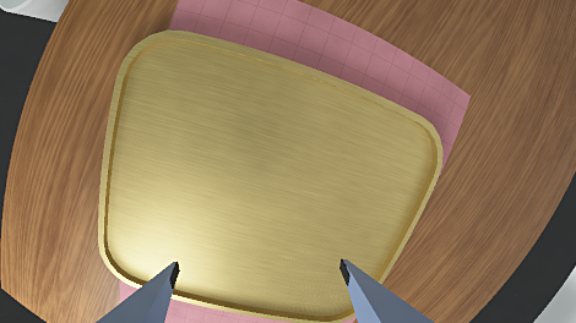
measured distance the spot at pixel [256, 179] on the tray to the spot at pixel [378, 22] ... 17 cm
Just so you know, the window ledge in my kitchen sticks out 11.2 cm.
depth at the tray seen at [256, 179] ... 22.7 cm
